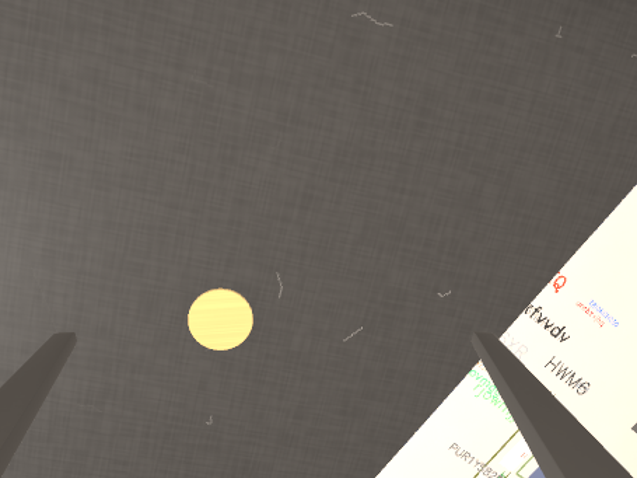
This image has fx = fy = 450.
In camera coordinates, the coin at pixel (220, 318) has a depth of 17.5 cm.
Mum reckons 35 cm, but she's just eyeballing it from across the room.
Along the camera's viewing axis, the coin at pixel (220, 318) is 17.5 cm out.
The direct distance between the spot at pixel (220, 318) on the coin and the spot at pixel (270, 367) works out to 3 cm.
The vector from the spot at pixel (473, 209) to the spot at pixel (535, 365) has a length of 7.6 cm.
